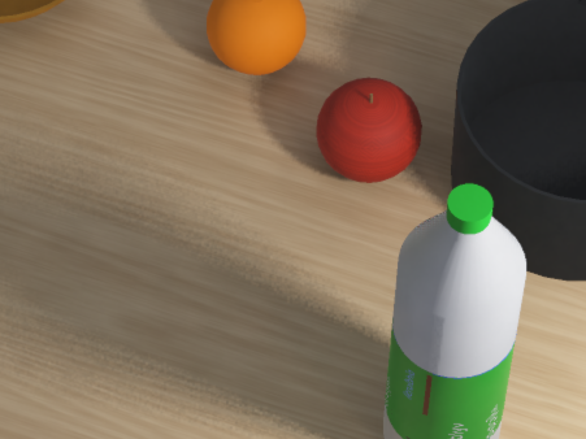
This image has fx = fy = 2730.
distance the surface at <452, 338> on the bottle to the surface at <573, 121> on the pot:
0.4 metres
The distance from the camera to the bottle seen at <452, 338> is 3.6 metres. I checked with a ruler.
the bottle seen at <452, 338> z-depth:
3.6 metres
